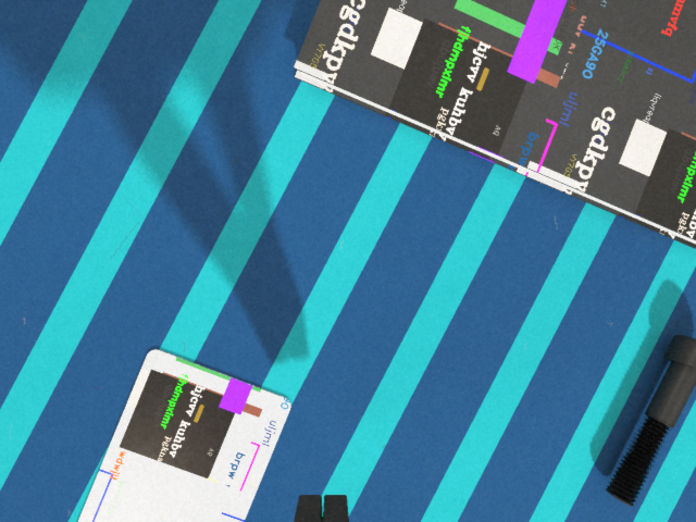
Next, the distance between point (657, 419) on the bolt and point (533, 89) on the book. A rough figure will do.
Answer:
About 13cm
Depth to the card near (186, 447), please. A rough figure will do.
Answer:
About 17cm
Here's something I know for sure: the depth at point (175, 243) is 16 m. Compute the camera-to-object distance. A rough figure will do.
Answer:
That 16 m doesn't fit this picture. I'd estimate 16cm.
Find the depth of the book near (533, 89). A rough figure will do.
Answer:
About 16cm
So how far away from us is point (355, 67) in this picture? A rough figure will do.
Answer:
About 16cm
